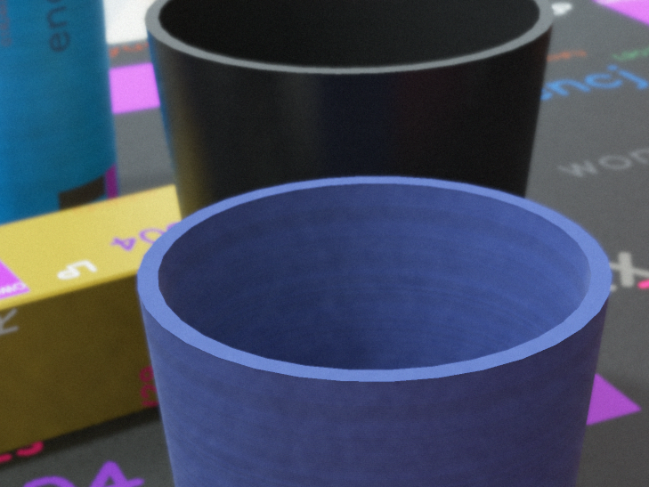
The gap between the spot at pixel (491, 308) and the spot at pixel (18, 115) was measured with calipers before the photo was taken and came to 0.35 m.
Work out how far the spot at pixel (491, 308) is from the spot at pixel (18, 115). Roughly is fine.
0.35 m
